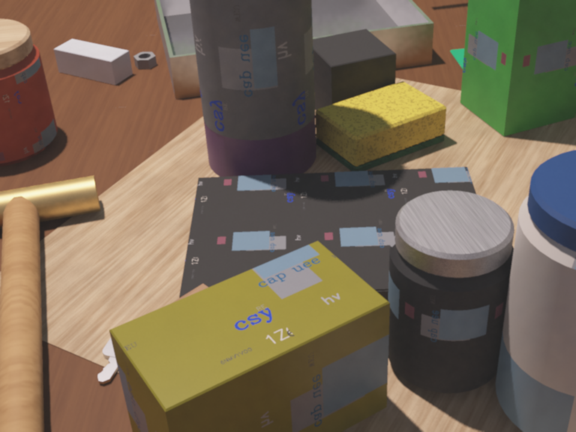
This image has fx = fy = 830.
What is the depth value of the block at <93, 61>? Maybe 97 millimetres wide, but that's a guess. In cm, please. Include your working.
Physical span ≈ 3.6 cm
Endpoints: (89, 79), (96, 43)
Span in pixels = √((96 − 89)² + (79 − 43)²) = 37 px
Depth = focal length × physical span ÷ span in pixels = 830 × 3.6 ÷ 37 = 80.8 cm
